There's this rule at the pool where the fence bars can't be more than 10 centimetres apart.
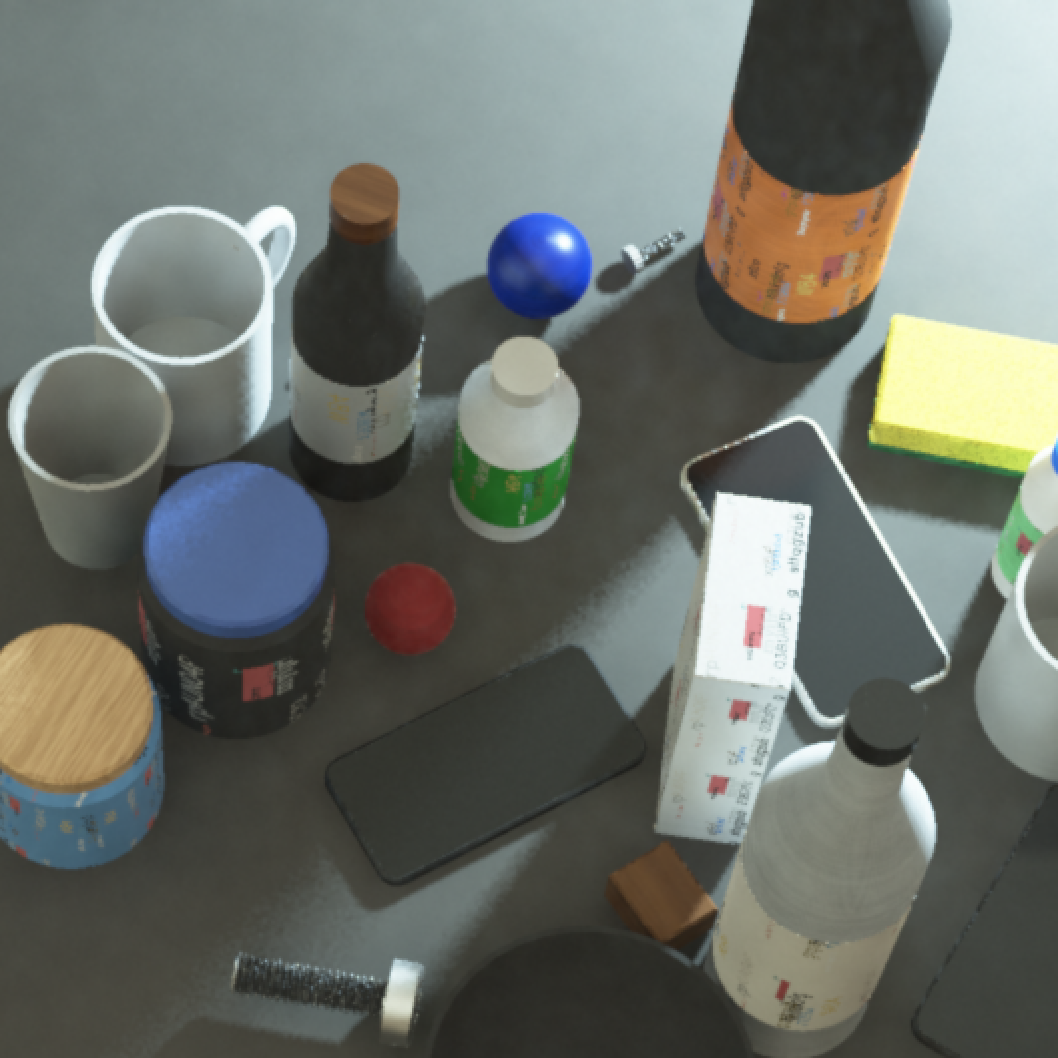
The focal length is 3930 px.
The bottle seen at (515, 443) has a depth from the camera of 179 centimetres.
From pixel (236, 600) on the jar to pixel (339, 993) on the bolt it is 18 centimetres.
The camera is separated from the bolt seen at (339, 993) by 175 centimetres.
